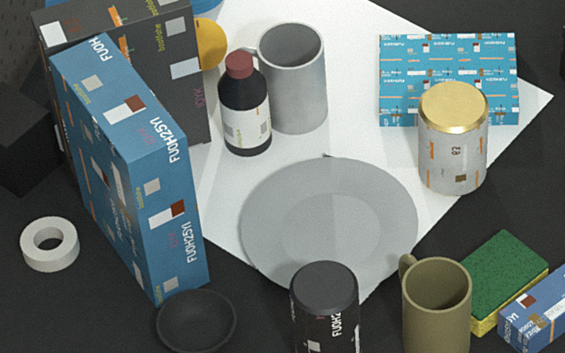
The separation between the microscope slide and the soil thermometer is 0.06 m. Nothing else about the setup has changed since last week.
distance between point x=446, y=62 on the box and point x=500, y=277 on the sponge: 0.32 m.
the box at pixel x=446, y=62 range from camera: 1.97 m.
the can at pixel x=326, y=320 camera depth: 1.64 m.
